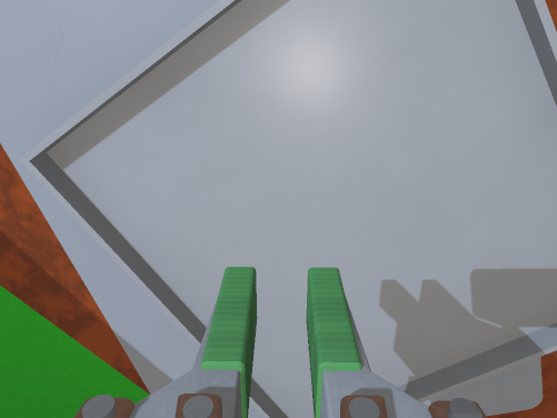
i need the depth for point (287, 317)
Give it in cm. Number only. 23.8
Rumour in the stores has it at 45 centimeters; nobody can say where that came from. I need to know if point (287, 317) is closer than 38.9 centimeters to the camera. Yes
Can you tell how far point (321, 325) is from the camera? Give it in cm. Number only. 8
